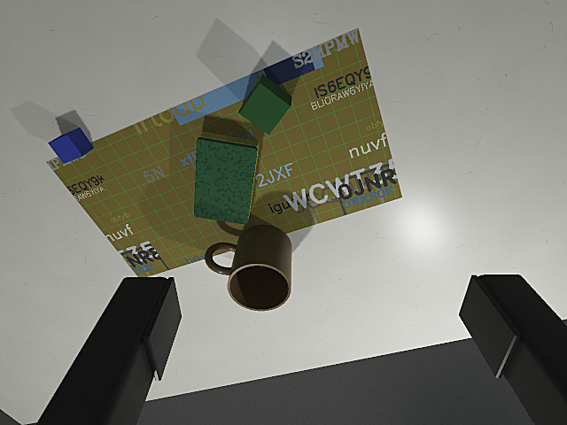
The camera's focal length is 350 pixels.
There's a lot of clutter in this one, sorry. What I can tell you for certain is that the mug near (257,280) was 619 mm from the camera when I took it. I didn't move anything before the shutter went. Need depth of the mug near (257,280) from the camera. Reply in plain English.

I'll go with the given 619 mm.

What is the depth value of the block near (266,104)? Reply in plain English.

That's 448 mm.

